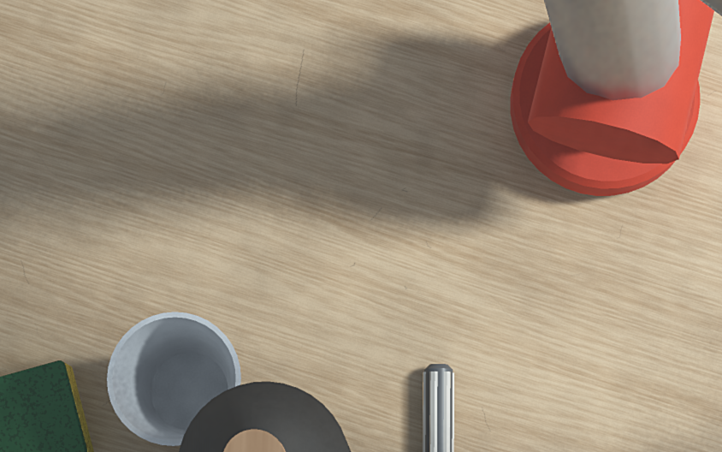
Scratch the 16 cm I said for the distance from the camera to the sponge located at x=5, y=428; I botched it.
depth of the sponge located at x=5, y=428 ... 128.2 cm
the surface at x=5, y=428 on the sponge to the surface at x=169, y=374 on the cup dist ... 10.6 cm
